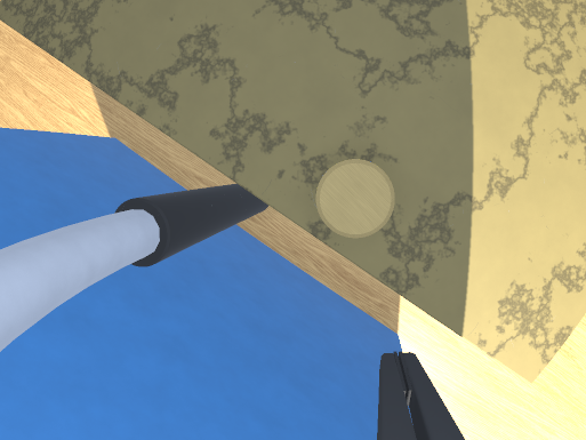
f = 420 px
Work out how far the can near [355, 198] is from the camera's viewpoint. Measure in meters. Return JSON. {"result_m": 0.384}
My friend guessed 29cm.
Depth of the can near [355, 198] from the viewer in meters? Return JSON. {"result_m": 0.384}
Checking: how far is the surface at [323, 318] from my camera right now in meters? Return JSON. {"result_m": 0.946}
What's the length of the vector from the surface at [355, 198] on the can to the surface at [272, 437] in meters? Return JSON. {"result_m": 0.306}
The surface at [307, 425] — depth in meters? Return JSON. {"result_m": 0.527}
